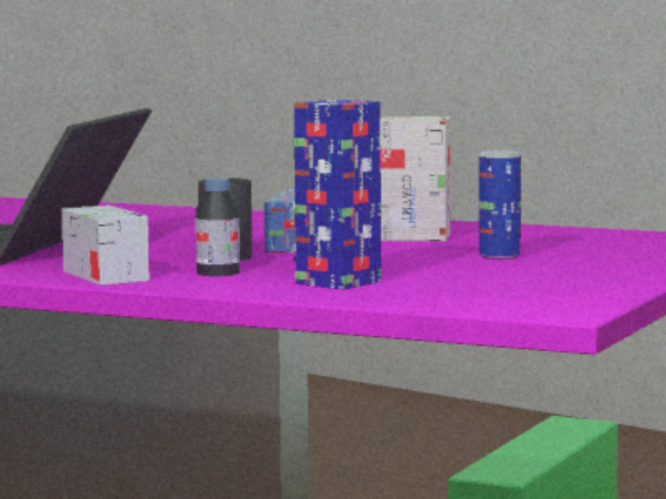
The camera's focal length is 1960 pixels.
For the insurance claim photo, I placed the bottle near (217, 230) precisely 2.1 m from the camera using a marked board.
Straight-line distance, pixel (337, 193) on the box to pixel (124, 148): 0.48 m.
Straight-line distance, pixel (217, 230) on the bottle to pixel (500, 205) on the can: 0.33 m.
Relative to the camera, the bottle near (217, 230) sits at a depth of 2.1 m.
